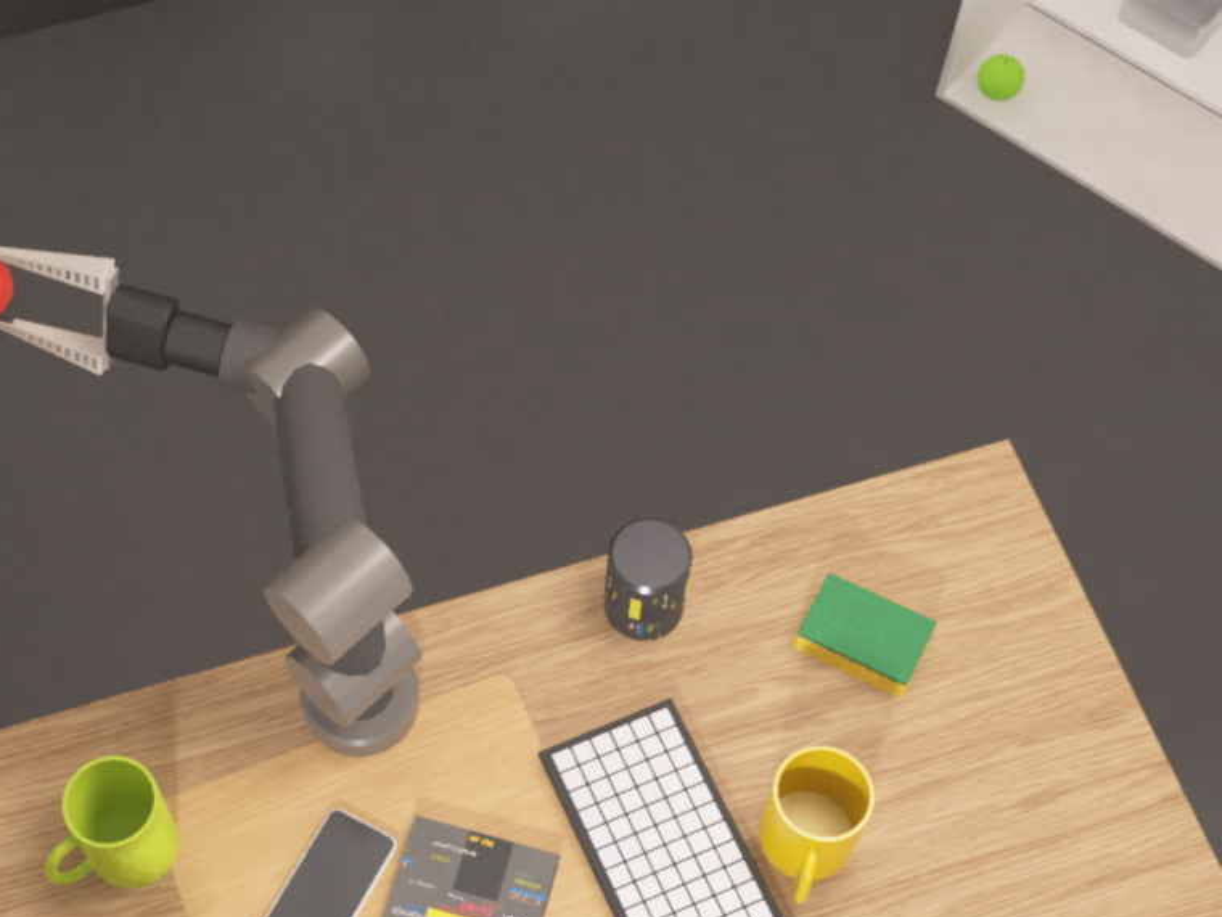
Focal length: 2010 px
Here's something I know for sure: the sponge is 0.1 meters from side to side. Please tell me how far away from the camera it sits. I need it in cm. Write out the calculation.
True span ≈ 10.0 cm (given)
Endpoints: (810, 609), (918, 659)
Span in pixels = √((918 - 810)² + (659 - 609)²) = 119 px
Depth = focal length × true span / span in pixels = 2010 × 10.0 / 119 = 168.9 cm
